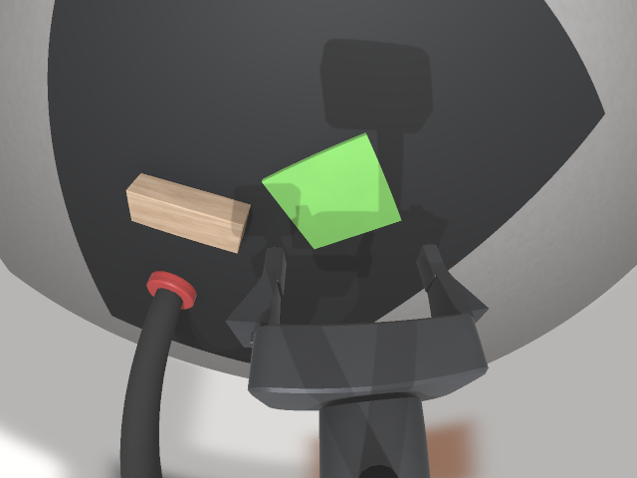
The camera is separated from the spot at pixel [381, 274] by 0.337 m.
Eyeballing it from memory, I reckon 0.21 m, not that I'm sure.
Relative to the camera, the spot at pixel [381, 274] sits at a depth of 0.337 m.
